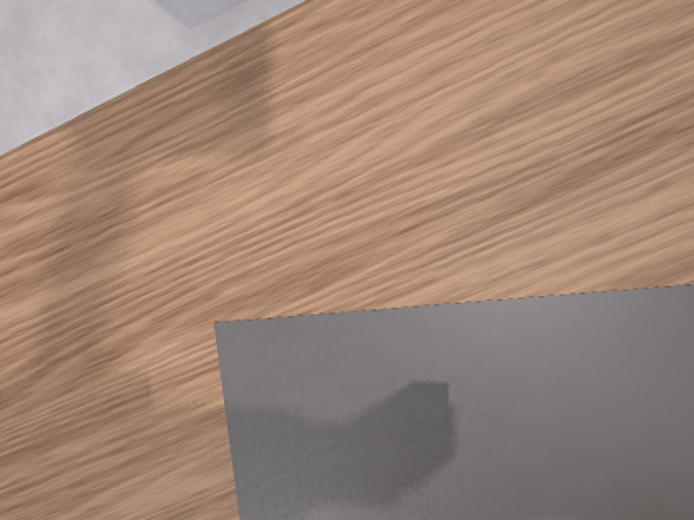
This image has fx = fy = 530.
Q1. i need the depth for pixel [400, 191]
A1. 15.4 centimeters

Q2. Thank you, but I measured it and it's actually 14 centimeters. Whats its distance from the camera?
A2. 14 centimeters

